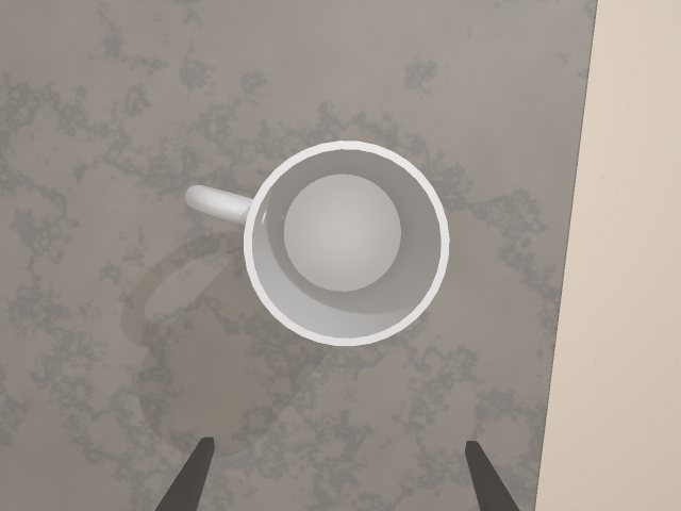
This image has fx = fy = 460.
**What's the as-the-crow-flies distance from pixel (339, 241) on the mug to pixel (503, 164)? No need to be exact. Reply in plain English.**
Looks like 11cm.

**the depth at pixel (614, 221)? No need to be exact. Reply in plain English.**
109cm from the camera.

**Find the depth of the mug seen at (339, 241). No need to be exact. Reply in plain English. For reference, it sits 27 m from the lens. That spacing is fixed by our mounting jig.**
Roughly 27cm. The 27 m figure must have the wrong number or unit.

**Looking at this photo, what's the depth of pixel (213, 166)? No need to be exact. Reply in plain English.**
Estimated at 27cm.

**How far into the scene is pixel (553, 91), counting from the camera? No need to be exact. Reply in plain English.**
27cm.

